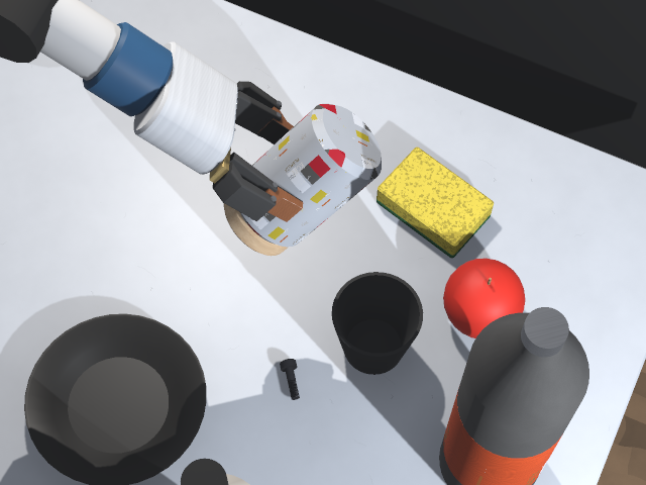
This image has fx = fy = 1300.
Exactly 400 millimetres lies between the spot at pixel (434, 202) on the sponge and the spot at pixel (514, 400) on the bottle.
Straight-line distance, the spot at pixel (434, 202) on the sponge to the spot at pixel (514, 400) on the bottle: 400 millimetres.
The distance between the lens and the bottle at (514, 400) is 1034 millimetres.
